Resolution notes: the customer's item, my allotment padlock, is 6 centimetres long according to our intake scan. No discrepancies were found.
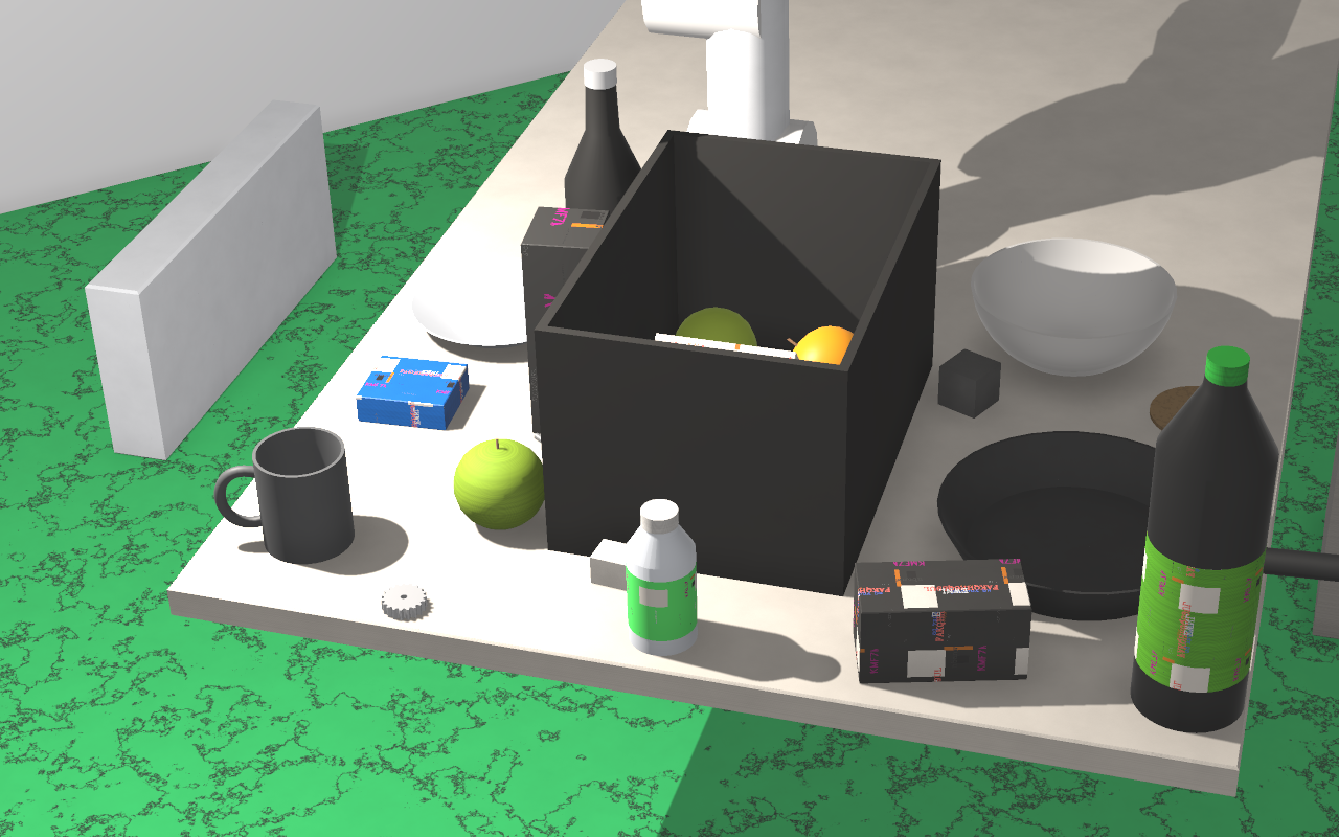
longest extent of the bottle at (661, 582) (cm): 13
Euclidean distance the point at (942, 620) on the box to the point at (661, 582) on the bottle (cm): 22
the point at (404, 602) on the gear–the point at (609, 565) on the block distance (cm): 17
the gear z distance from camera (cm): 197
